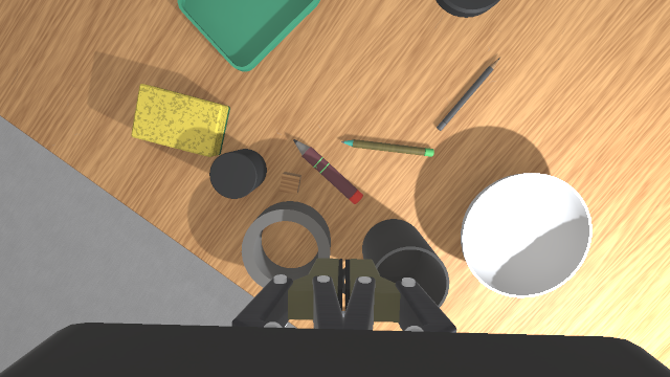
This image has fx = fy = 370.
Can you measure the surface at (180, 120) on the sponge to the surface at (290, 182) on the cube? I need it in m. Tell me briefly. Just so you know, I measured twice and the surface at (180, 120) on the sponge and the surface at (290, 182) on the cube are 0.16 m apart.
The answer is 0.16 m.
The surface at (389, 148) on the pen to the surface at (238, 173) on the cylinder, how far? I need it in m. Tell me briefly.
I get 0.204 m.
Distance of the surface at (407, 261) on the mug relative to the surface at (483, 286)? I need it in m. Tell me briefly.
Straight line: 0.121 m.
